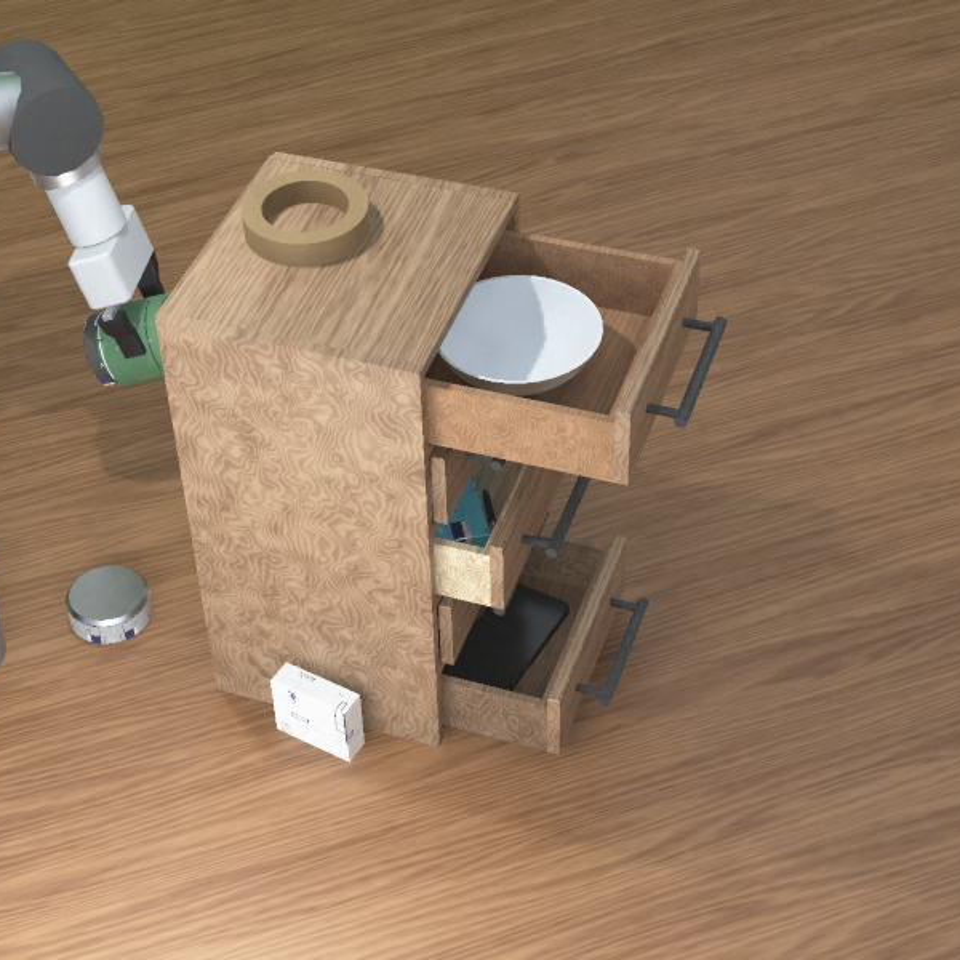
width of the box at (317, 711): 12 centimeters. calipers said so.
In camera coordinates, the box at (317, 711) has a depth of 240 centimeters.
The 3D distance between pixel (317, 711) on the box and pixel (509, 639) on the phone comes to 28 centimeters.
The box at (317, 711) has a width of 12 centimeters.
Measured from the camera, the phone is 253 centimeters away.
